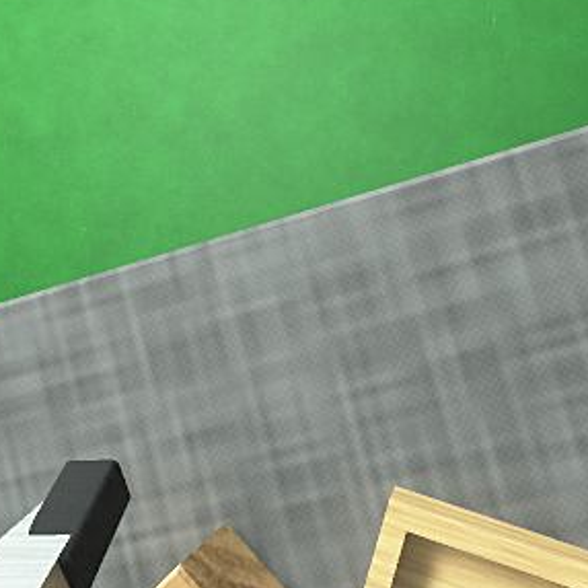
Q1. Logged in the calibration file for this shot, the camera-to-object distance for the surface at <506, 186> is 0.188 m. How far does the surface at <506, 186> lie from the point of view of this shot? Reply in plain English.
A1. The surface at <506, 186> has a depth from the camera of 0.188 m.

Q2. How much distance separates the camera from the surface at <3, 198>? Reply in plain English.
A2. Measured from the camera, the surface at <3, 198> is 1.324 m away.

